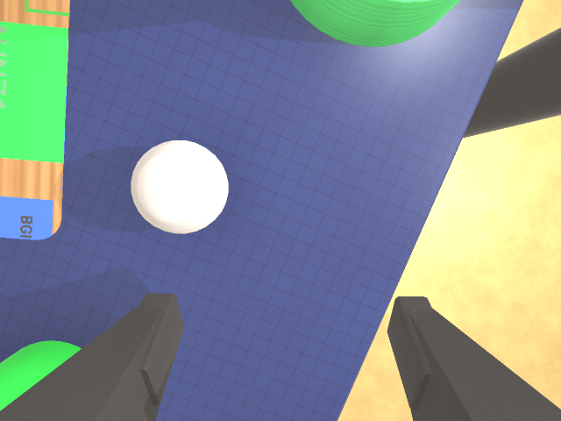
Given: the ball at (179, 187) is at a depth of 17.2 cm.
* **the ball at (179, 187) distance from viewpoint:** 17.2 cm
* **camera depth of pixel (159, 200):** 17.3 cm
